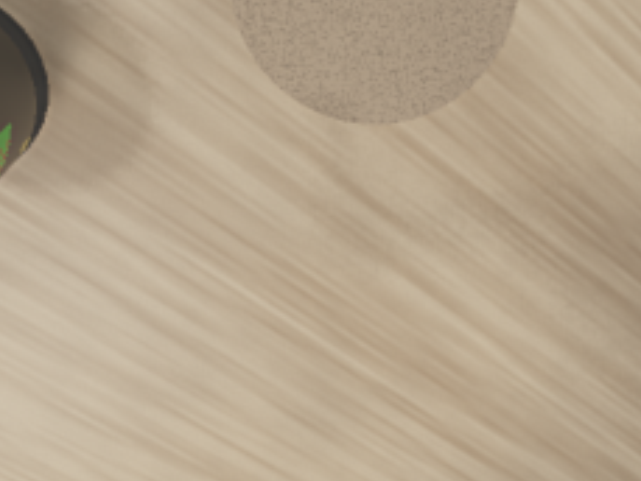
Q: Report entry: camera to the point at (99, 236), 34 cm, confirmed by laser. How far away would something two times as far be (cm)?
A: That comes to 68 cm.
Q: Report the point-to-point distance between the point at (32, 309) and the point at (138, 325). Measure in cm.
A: 4 cm
